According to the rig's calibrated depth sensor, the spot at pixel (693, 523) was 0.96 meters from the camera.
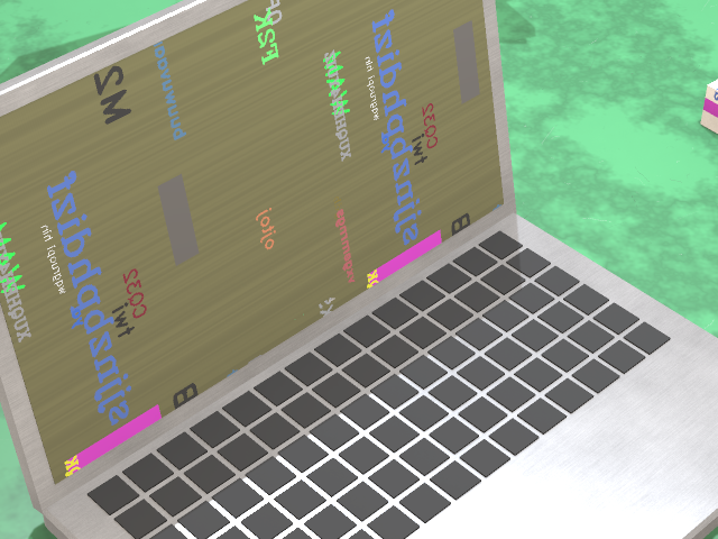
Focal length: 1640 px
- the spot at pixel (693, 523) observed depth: 0.96 meters
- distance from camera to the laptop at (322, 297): 1.069 meters
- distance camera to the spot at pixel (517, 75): 1.343 meters
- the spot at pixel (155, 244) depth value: 0.958 meters
